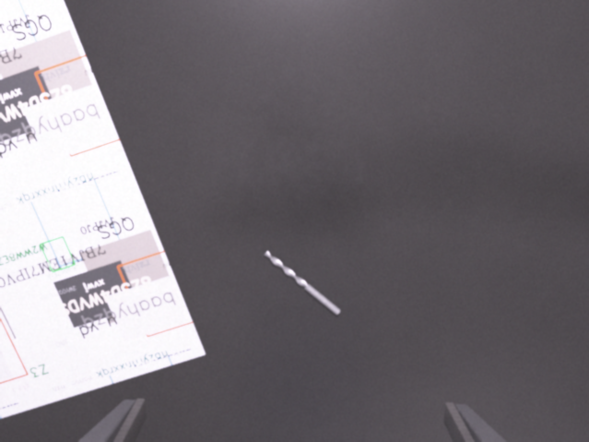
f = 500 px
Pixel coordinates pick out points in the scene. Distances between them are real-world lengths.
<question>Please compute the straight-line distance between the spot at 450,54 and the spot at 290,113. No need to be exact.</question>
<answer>3 in</answer>
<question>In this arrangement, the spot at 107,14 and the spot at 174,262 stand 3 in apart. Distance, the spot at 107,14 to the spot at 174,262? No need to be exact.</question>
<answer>3 in</answer>
